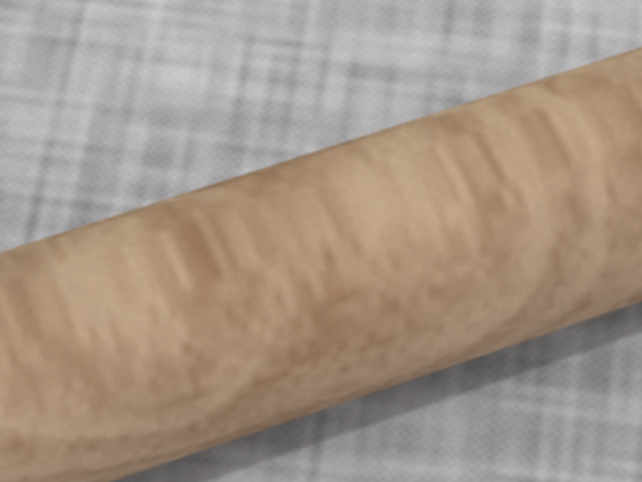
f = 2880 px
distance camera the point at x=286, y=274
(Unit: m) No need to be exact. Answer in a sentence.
It's about 0.28 m away.

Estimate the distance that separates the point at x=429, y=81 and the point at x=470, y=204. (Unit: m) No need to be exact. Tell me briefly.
Around 0.04 m.

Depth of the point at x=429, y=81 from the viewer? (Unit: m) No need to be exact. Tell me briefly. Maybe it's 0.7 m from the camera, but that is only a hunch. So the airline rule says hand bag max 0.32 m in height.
Around 0.32 m.

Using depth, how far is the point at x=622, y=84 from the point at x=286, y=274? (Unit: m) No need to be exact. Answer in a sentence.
It comes to 0.04 m.

